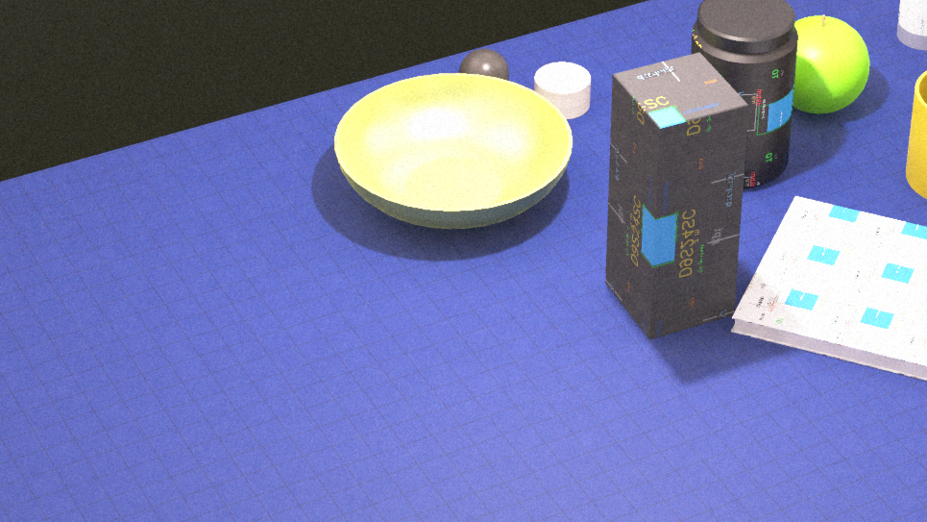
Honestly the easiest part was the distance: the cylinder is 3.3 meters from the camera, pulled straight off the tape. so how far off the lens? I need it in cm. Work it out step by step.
Distance ≈ 330.0 cm (as stated)
Answer: 330.0 cm
